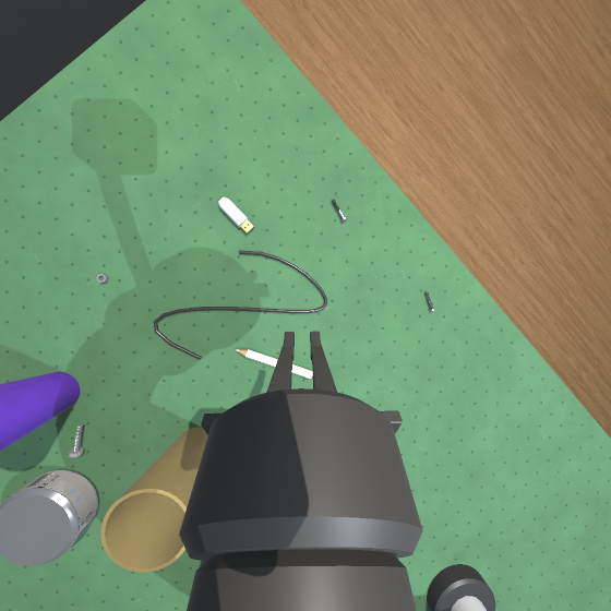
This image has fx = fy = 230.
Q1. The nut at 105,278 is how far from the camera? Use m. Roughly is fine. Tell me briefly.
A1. 0.27 m from the camera.

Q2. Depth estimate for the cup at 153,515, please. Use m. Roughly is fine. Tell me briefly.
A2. Around 0.22 m.

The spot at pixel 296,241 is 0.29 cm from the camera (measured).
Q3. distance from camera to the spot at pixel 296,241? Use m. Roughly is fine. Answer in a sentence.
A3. That 0.29 cm doesn't fit this picture. I'd estimate 0.29 m.

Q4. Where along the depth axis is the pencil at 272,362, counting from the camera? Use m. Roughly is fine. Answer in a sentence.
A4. It's about 0.29 m away.

